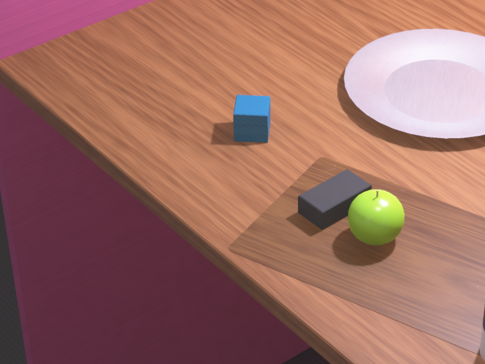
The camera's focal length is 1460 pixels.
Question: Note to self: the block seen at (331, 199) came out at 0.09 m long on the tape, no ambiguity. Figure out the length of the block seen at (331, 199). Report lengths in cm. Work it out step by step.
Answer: Actual size = 9.0 cm (from the question)
So the length is 9.0 cm.
